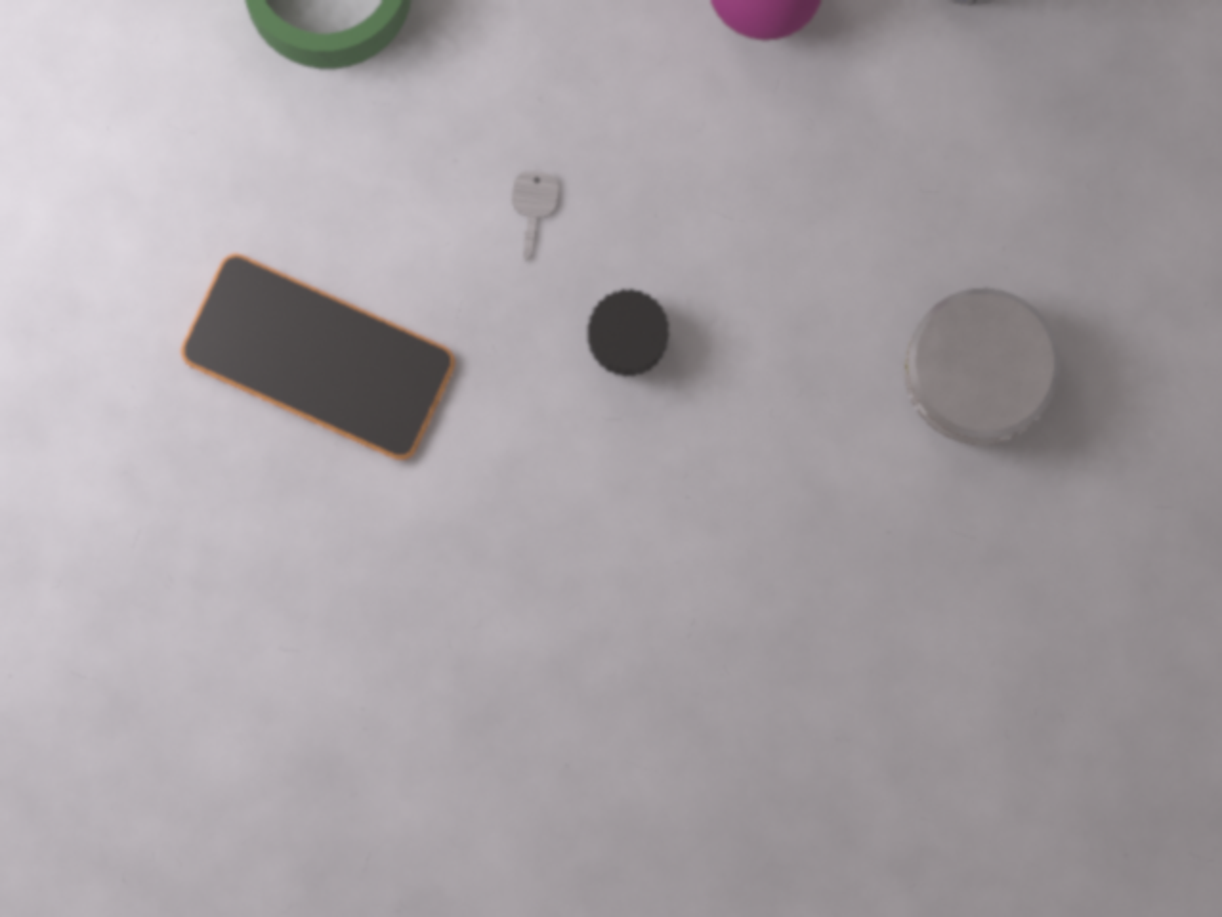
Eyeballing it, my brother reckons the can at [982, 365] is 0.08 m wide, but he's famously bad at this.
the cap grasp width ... 0.04 m
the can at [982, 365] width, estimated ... 0.09 m
